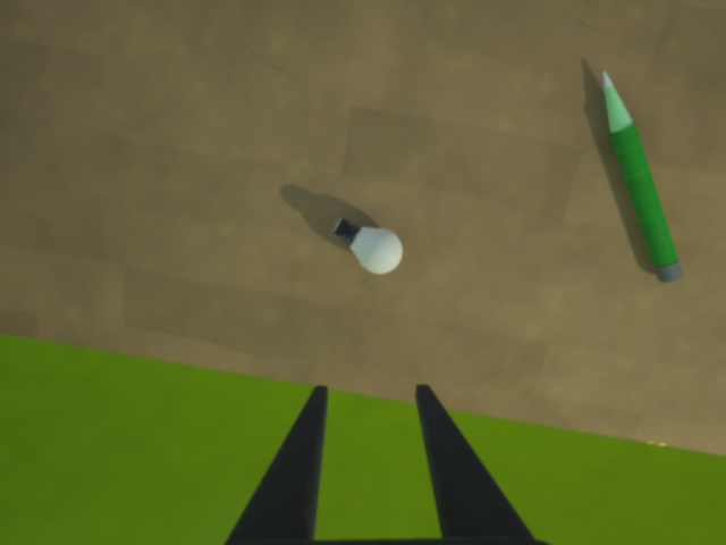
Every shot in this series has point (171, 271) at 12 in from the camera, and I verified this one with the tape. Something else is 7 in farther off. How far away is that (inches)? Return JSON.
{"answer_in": 19}
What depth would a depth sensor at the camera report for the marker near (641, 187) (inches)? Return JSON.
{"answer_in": 10.7}
